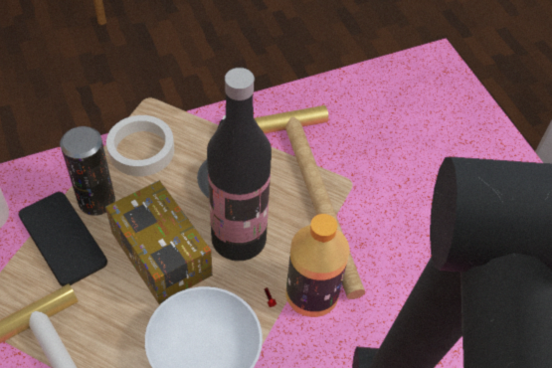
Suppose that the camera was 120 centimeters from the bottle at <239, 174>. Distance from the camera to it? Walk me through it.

Distance from the camera = 120.0 cm (your figure)
There's nothing to calculate: the depth is 120.0 cm.
